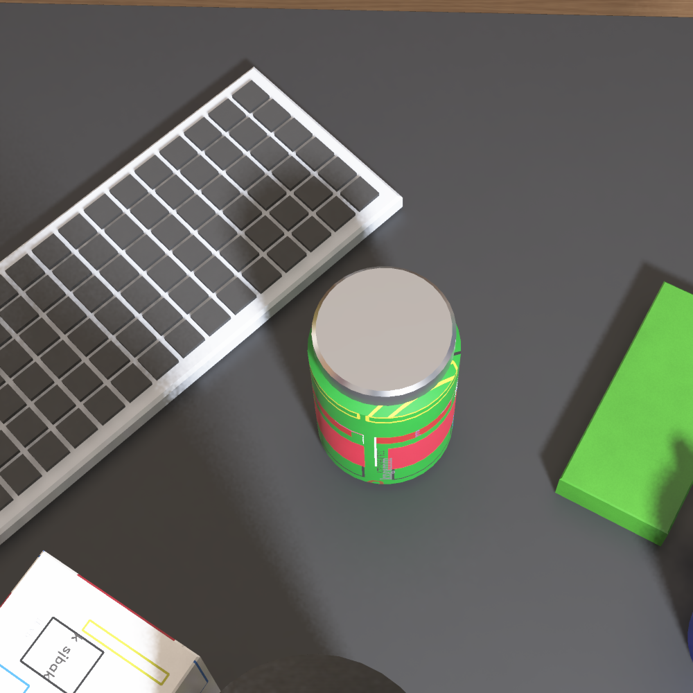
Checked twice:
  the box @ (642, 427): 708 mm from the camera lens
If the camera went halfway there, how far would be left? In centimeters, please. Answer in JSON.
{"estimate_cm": 35.4}
